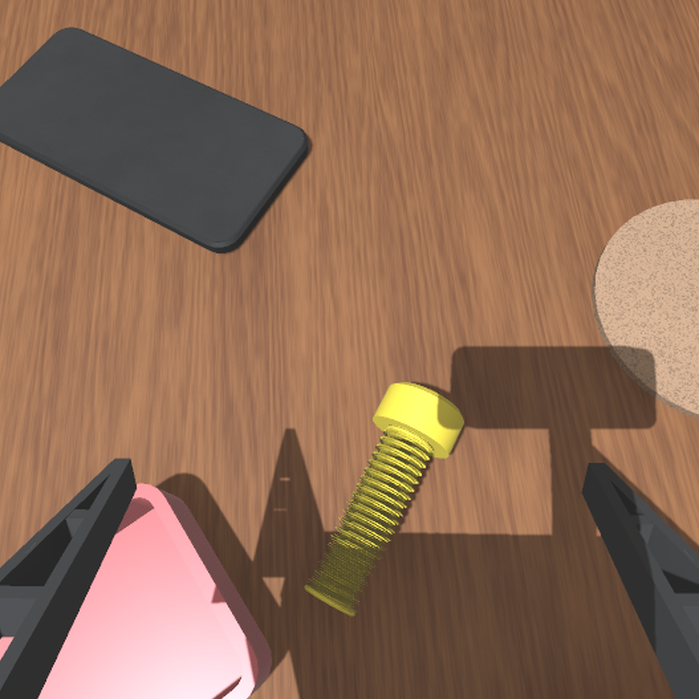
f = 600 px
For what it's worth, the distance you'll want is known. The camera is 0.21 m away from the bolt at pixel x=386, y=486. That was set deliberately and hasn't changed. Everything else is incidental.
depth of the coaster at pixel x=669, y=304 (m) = 0.25
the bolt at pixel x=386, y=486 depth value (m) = 0.21
